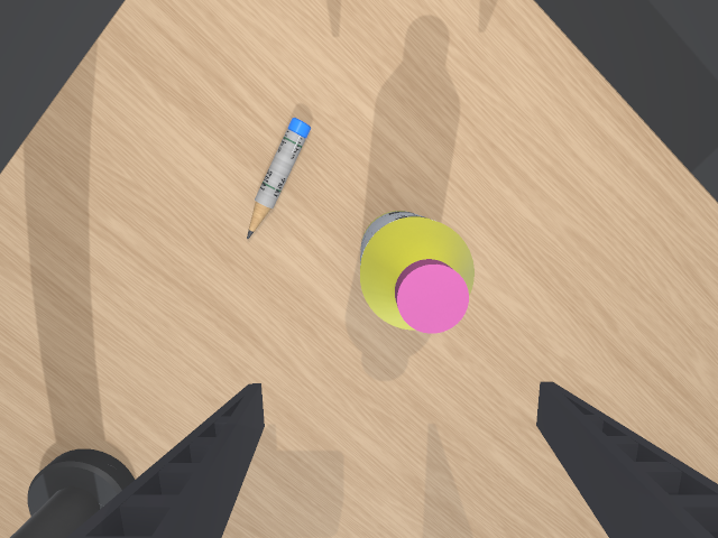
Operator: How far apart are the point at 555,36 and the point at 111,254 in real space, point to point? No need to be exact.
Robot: 0.39m
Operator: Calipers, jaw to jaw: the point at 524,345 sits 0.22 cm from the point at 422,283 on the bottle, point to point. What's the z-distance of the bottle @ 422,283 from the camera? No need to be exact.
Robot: 0.16m
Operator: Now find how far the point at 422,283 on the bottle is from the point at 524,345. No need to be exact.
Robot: That 0.22 cm doesn't fit this picture. I'd estimate 0.22m.
